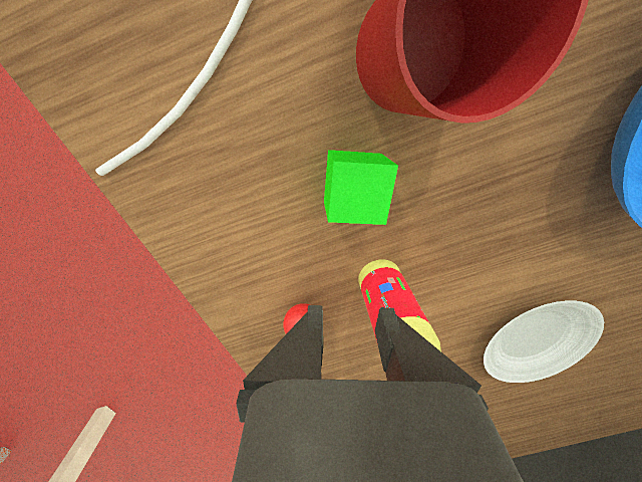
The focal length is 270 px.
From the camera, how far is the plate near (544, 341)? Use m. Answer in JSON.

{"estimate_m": 0.36}

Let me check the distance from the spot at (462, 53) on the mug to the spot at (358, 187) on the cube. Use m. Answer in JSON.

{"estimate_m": 0.126}

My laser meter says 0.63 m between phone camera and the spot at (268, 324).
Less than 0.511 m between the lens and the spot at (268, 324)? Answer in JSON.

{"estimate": false}

